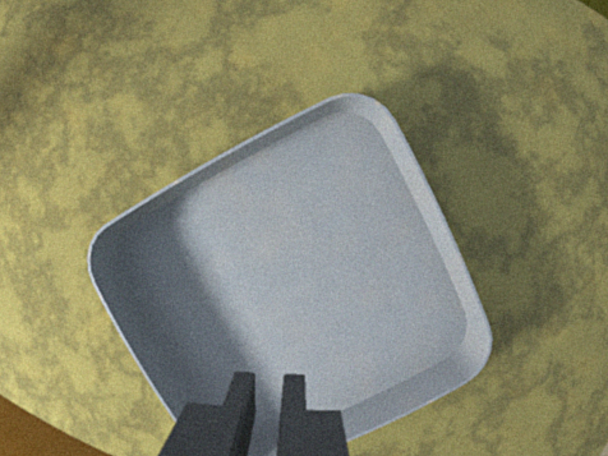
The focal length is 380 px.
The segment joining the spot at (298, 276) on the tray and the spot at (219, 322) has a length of 7.2 cm.
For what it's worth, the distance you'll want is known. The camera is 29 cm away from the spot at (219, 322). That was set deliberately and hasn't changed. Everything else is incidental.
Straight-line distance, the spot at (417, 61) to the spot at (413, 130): 5.7 cm.
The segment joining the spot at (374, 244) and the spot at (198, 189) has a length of 13.9 cm.
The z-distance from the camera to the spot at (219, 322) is 29 cm.
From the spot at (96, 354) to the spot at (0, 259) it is 13.8 cm.
